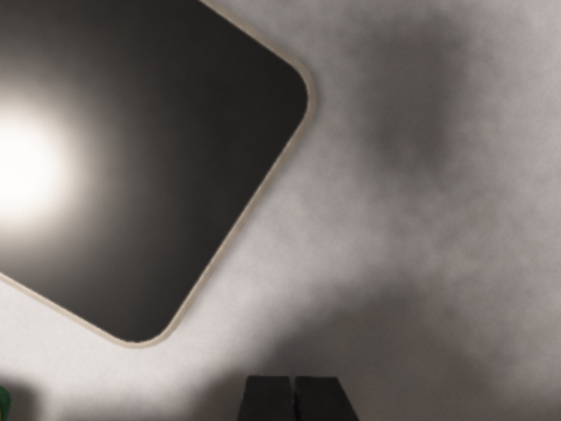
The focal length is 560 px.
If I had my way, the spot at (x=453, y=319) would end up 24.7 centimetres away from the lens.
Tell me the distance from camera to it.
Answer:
approx. 13 centimetres
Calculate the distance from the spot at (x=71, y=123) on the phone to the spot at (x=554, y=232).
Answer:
approx. 10.8 centimetres
